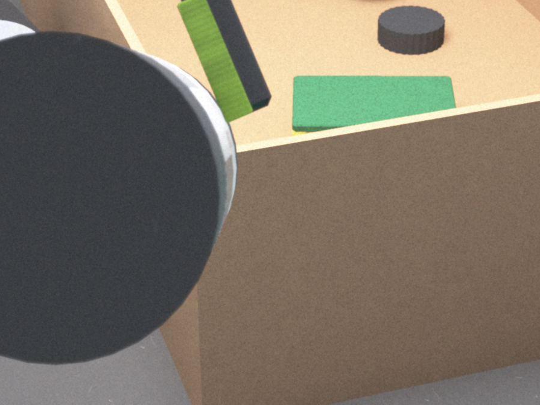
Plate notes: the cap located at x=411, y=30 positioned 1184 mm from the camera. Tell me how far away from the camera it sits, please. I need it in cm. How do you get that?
Distance from the camera = 118.4 cm, as given
Answer: 118.4 cm
